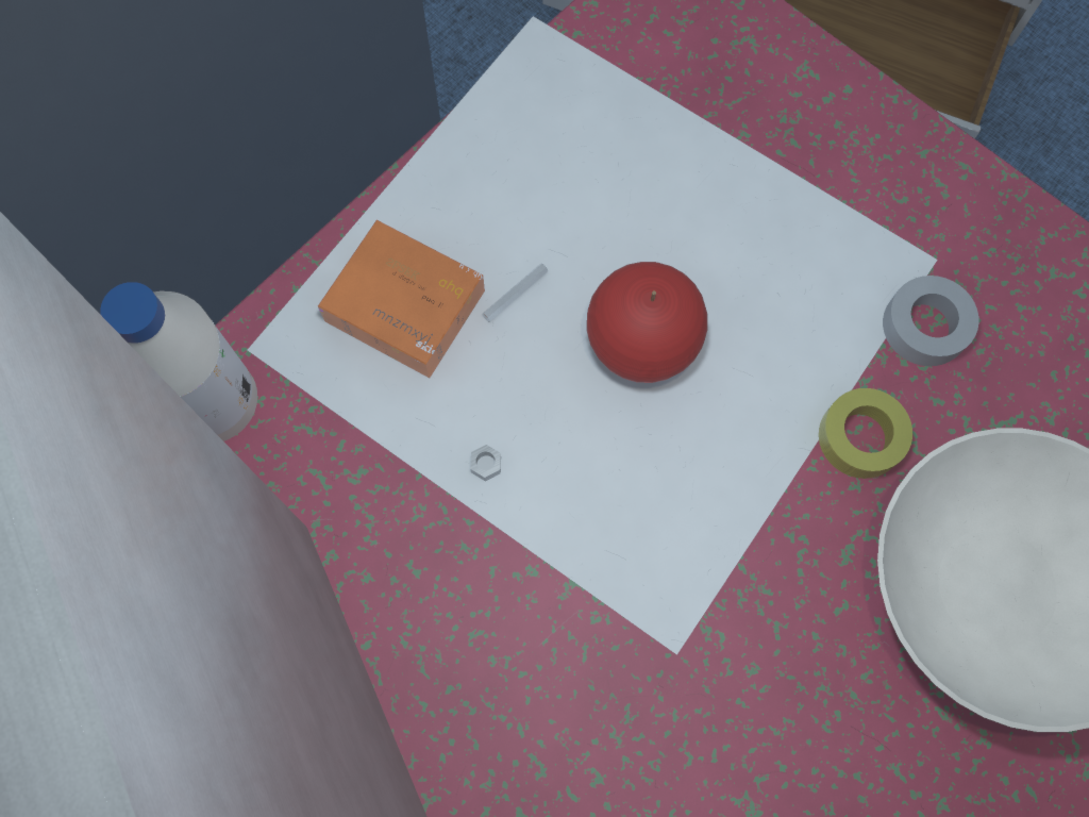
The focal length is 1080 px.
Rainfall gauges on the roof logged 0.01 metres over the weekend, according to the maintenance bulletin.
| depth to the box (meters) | 0.716 |
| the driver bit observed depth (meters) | 0.741 |
